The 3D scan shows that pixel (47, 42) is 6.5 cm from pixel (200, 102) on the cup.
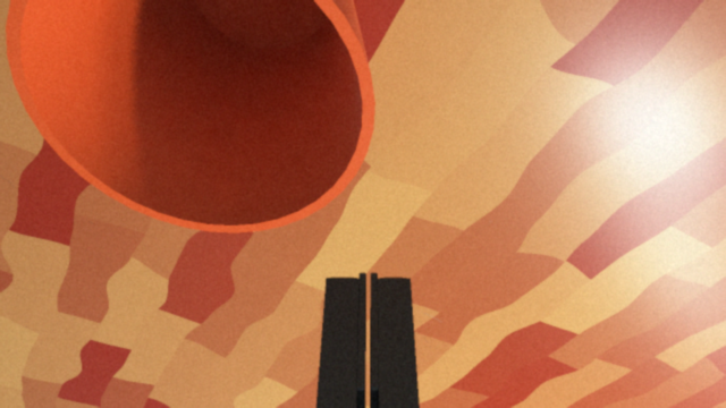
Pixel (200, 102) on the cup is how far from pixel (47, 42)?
6.5 cm.
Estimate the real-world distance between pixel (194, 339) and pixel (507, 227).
Around 24.4 cm.
